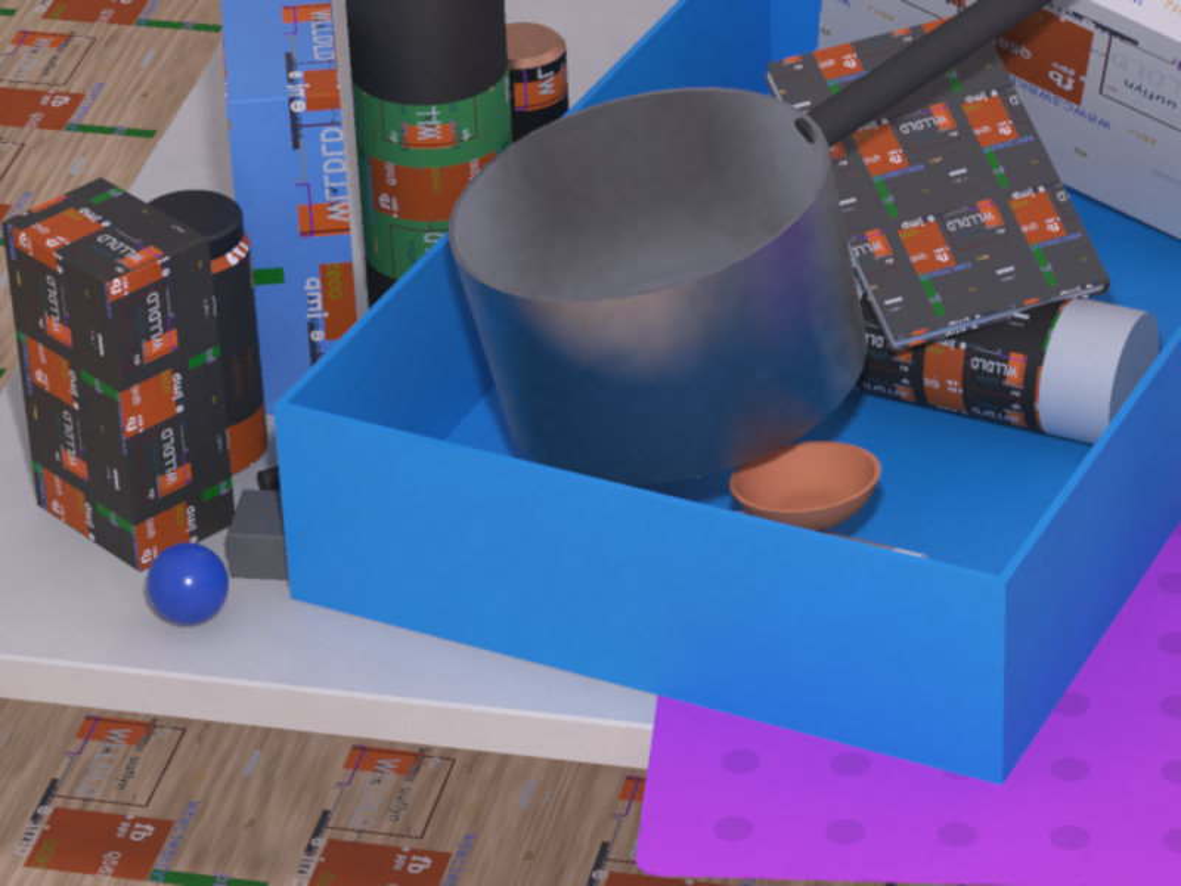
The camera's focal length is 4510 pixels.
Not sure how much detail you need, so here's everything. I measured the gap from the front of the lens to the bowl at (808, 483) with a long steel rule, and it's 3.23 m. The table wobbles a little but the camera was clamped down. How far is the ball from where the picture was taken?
3.21 m
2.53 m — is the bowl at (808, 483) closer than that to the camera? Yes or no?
no
